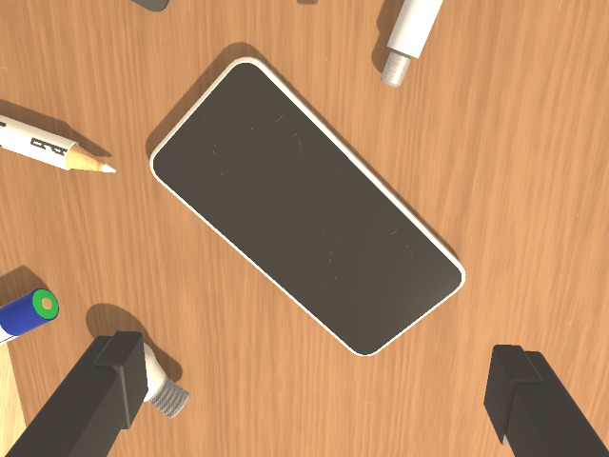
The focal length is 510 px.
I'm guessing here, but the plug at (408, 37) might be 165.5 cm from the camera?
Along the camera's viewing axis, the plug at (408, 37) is 20.5 cm out.
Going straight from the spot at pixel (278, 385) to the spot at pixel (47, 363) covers 13.4 cm.
